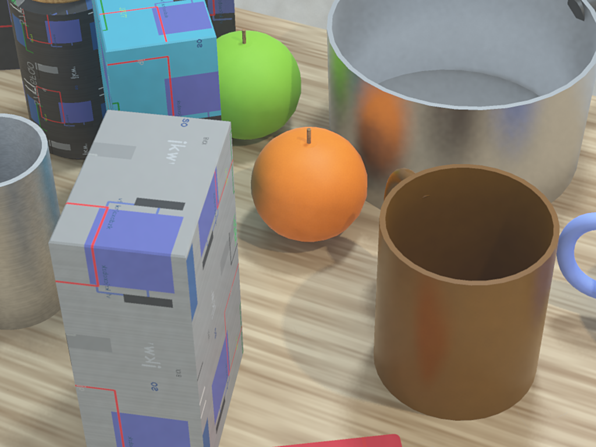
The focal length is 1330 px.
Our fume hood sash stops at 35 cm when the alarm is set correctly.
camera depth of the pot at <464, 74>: 93.7 cm
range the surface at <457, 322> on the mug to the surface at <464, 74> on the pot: 31.8 cm
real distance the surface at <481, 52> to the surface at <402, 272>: 31.2 cm
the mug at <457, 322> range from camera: 66.2 cm
